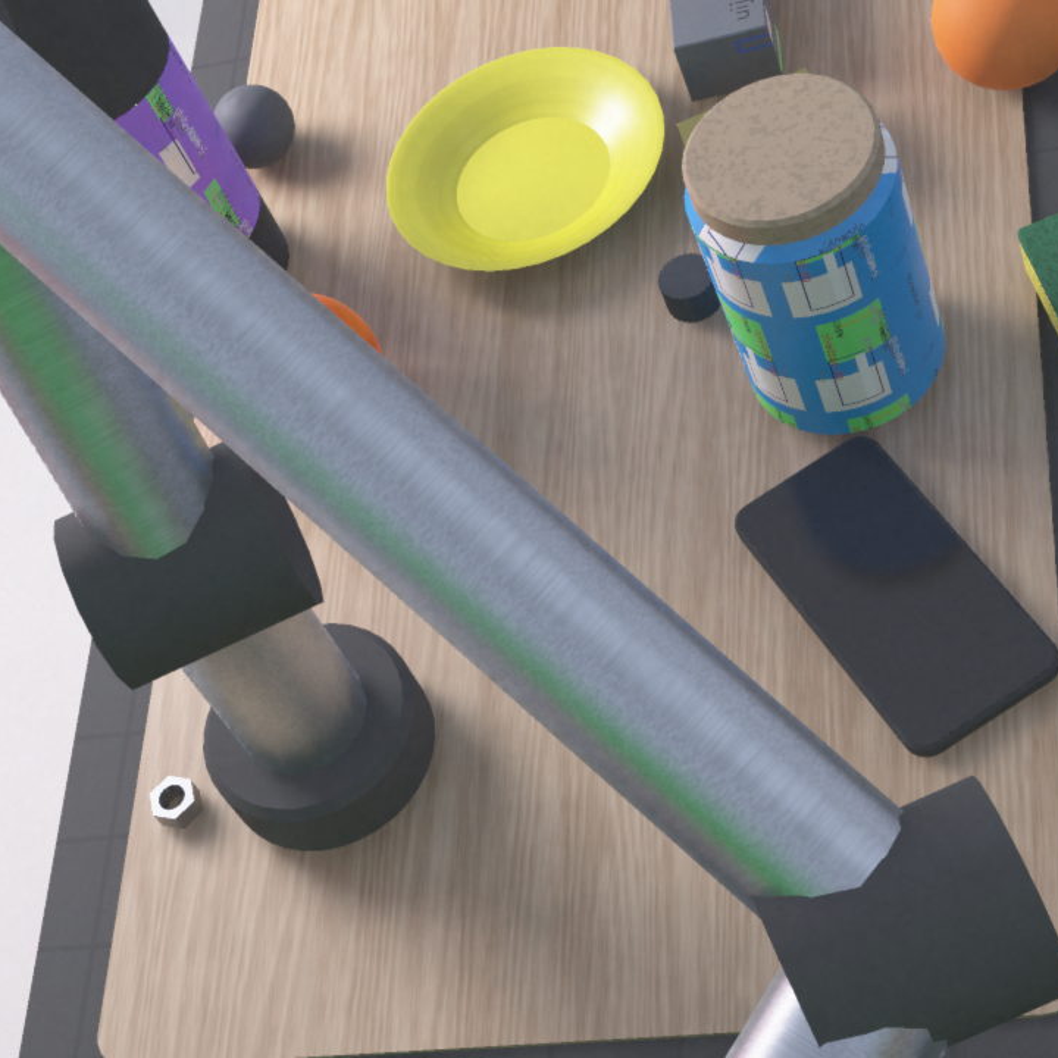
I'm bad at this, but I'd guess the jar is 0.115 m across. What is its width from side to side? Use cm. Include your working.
Distance ≈ 103.2 cm
Endpoints: (716, 291), (912, 217)
Size in pixels = sqrt((912 - 716)^2 + (291 - 217)^2) = 210 px
Focal length ≈ 2530 px
True size = distance * size in pixels / focal length = 103.2 * 210 / 2530 = 8.6 cm
